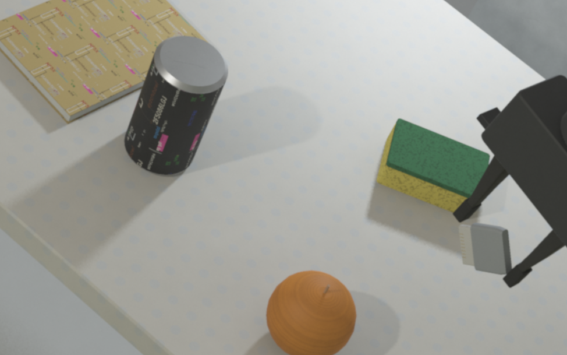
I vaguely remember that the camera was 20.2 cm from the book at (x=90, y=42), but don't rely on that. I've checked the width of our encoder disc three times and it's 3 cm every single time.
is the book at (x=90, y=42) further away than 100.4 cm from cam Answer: Yes.
